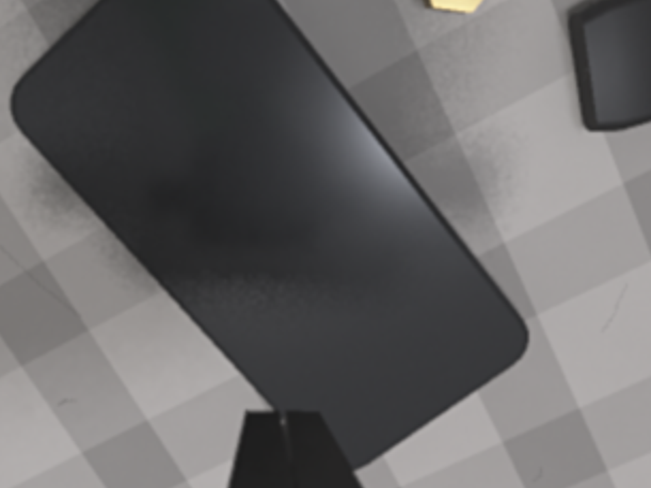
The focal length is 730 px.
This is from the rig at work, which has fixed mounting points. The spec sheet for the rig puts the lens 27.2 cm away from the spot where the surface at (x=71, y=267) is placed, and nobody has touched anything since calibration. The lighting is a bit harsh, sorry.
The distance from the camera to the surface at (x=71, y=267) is 27.2 cm.
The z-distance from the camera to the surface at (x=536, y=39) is 27.3 cm.
